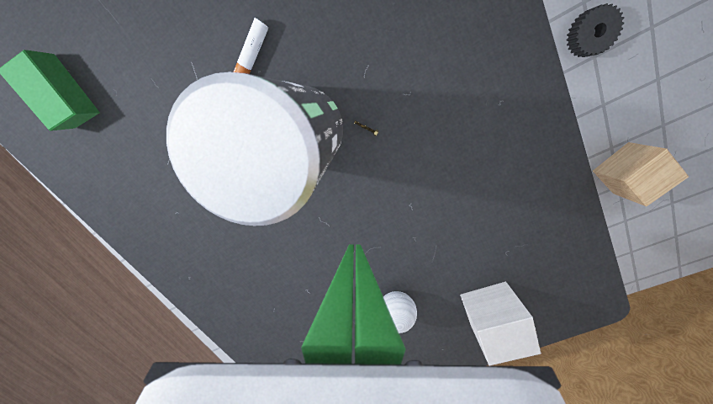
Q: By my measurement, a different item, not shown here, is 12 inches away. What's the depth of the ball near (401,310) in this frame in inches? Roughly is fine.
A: 10 inches
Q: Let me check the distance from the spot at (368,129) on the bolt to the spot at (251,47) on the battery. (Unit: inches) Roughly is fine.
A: 4 inches
